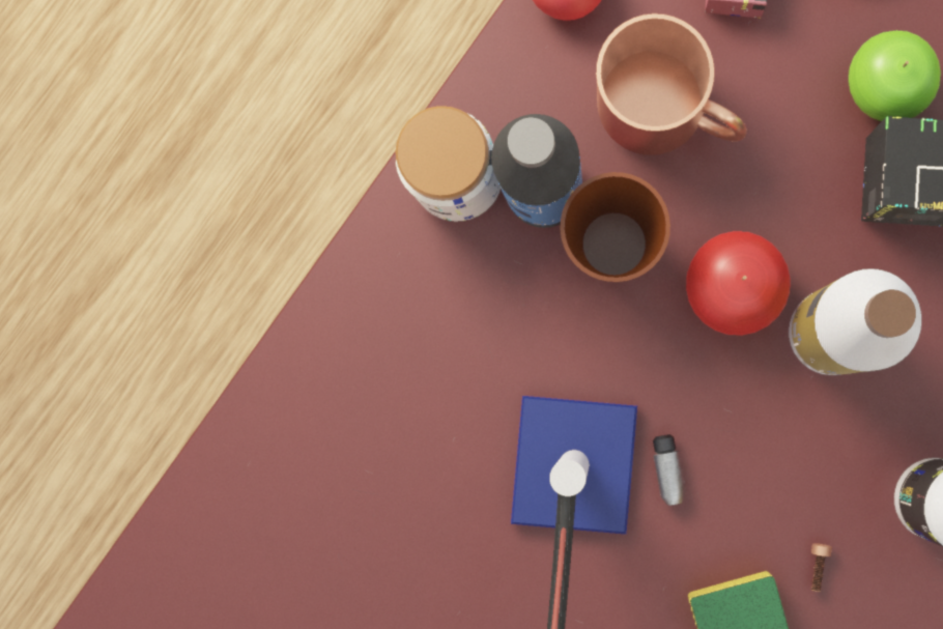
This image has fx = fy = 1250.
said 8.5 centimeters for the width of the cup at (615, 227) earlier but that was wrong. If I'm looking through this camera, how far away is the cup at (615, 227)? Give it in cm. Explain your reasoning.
True size ~ 7.9 cm
Opposite edges: (561, 226), (669, 226)
Size in the image = 669 - 561 = 108 px
Distance = focal length * true size / size in the image = 1250 * 7.9 / 108 = 91.4 cm
